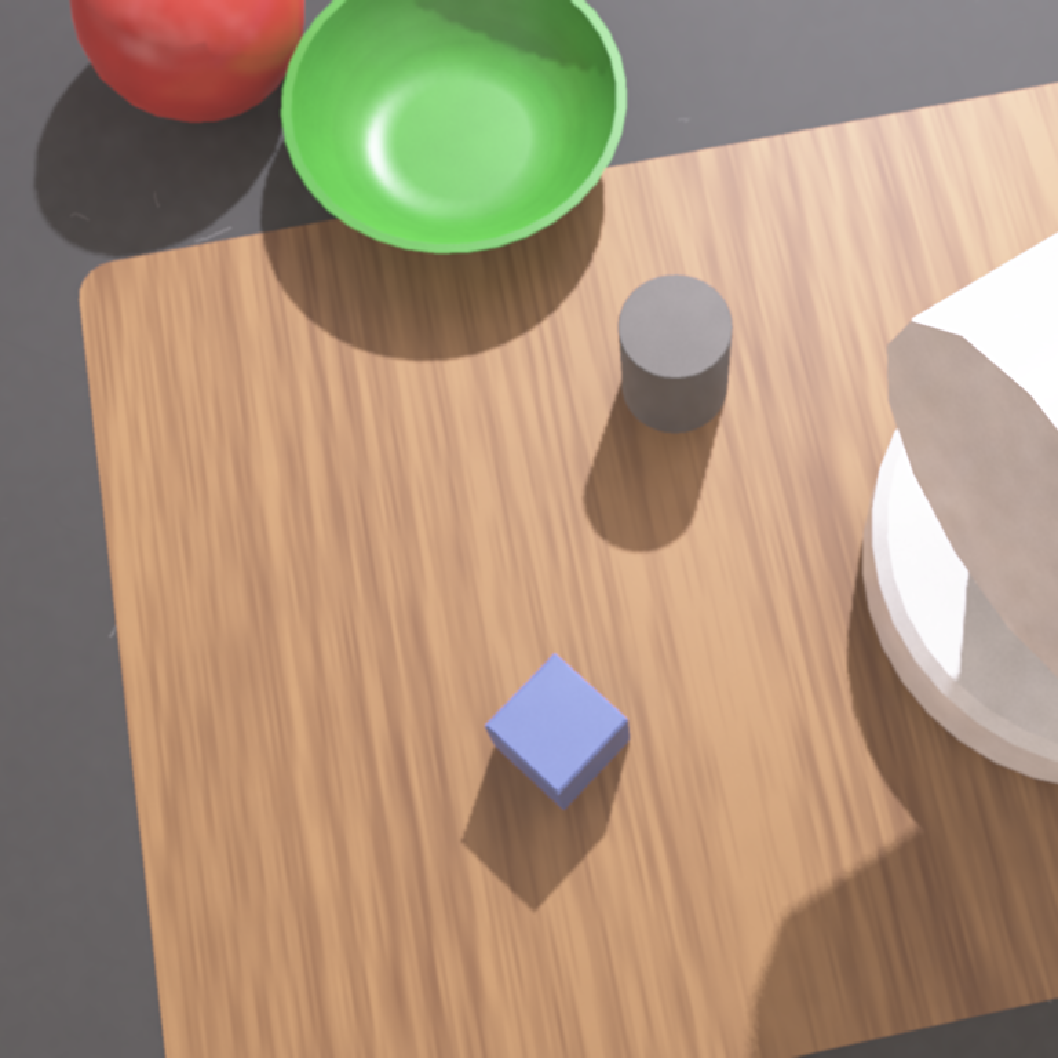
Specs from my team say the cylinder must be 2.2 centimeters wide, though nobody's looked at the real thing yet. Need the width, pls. 3.2 centimeters
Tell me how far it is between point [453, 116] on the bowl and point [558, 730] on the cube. 21.8 centimeters
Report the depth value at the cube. 47.4 centimeters
